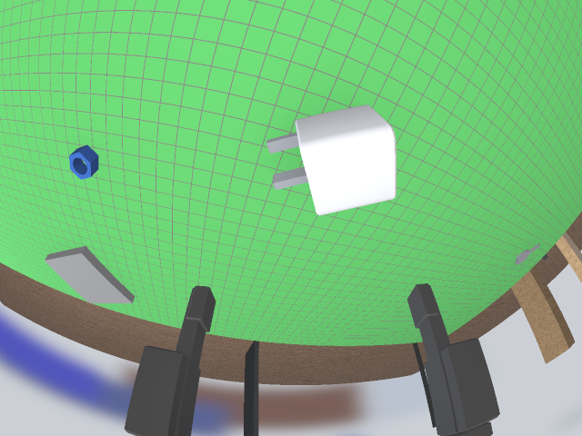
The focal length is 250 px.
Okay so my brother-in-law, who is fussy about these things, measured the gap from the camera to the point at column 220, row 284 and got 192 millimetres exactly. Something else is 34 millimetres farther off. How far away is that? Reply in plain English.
That would be 226 millimetres.
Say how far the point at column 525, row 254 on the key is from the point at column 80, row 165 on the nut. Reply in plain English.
Straight line: 408 millimetres.
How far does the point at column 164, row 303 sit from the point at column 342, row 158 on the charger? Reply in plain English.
I get 219 millimetres.
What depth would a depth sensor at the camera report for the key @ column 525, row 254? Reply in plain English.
It's 197 millimetres away.
